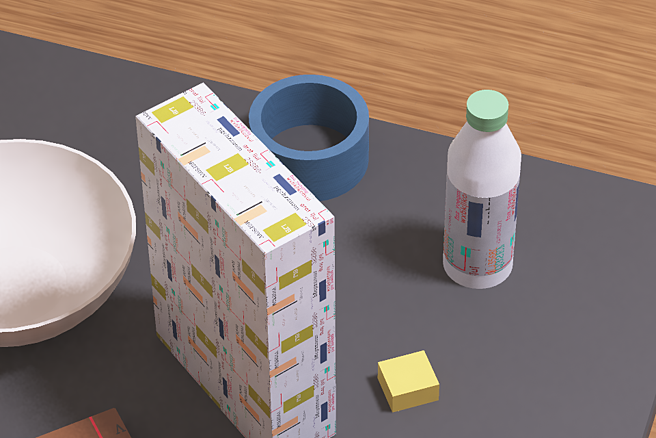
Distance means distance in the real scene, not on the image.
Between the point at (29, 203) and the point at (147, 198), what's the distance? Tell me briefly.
About 0.22 m apart.
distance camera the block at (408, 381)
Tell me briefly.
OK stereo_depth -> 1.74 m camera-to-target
From what you told me, 1.74 m.
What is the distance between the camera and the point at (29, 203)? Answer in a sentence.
The camera is 1.86 m from the point at (29, 203).
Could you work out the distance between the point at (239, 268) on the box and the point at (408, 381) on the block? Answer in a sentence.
It comes to 0.22 m.
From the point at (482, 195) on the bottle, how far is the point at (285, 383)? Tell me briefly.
Straight line: 0.22 m.
